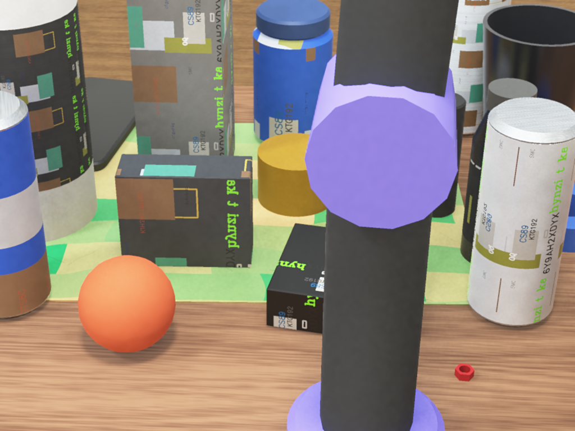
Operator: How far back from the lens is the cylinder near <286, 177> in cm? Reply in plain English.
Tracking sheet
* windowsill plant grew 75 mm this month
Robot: Approximately 75.3 centimeters.
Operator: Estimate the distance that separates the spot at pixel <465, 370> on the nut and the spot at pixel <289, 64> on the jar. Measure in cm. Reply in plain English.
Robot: That's roughly 29.1 centimeters.
